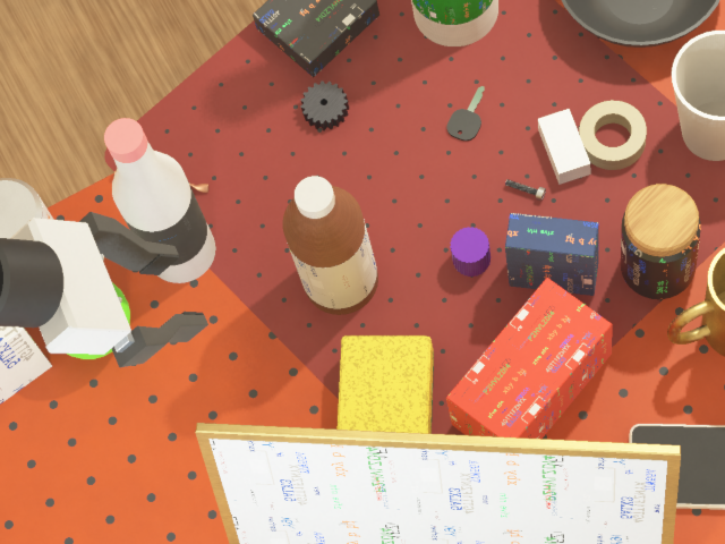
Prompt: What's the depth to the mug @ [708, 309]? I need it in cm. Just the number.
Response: 159

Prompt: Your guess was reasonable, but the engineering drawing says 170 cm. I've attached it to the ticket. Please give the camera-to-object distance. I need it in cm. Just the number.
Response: 170

